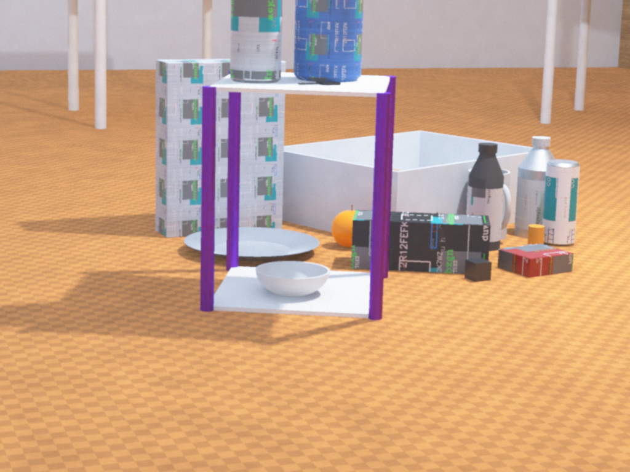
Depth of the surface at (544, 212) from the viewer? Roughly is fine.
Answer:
7 ft
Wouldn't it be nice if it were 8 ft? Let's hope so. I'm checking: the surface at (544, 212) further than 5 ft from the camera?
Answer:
yes
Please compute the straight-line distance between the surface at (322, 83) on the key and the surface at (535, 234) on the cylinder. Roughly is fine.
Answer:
2 ft
